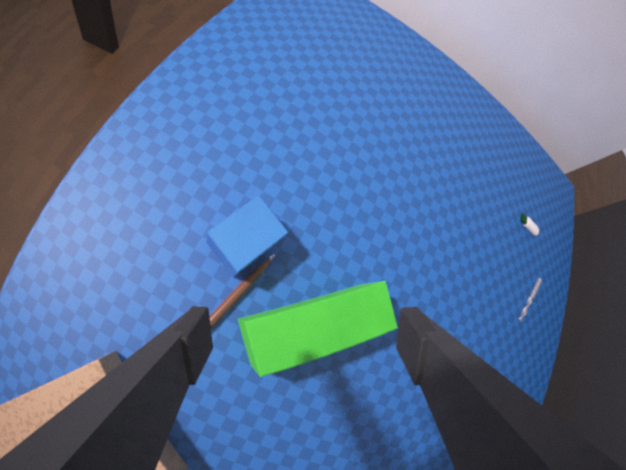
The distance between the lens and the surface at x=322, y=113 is 12.7 inches.
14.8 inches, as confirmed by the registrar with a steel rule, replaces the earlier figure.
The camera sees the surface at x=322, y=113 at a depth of 14.8 inches.
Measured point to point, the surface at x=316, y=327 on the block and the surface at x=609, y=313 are 25.9 inches apart.
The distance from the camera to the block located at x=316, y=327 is 10.2 inches.
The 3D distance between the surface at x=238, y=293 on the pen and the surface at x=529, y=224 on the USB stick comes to 18.6 inches.
